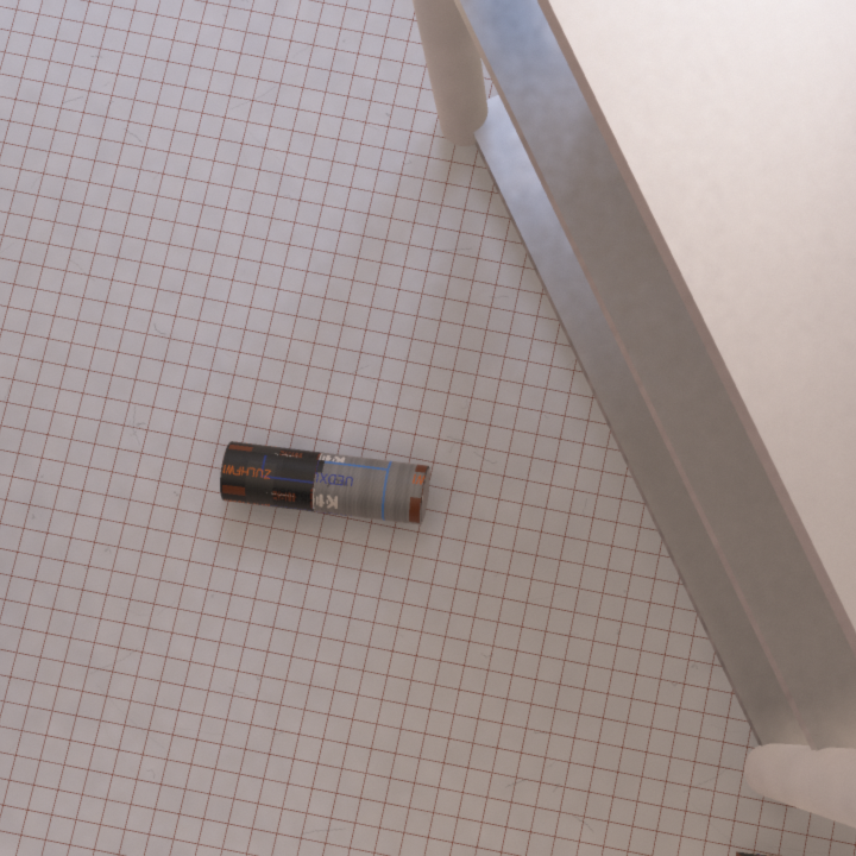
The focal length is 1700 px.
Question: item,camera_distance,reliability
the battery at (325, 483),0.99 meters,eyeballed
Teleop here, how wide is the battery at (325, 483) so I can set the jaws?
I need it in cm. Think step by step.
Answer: Distance from the camera ≈ 58.7 cm
Endpoints: (321, 511), (328, 453)
Apparent size = √((328 − 321)² + (511 − 453)²) = 58 px
Physical size = distance from the camera × apparent size / focal length = 58.7 × 58 / 1700 = 2.0 cm
